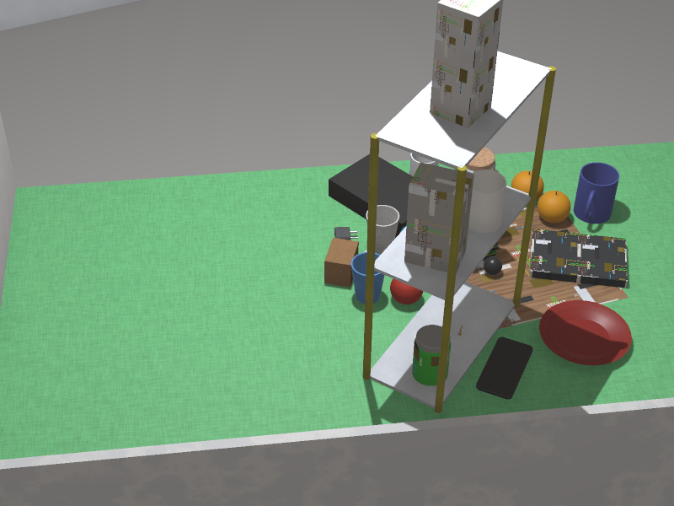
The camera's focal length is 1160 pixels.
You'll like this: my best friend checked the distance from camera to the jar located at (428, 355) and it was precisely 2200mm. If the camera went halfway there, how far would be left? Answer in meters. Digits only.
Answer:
1.1
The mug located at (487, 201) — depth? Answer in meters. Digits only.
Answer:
2.11
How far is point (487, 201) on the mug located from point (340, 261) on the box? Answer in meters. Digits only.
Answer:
0.44
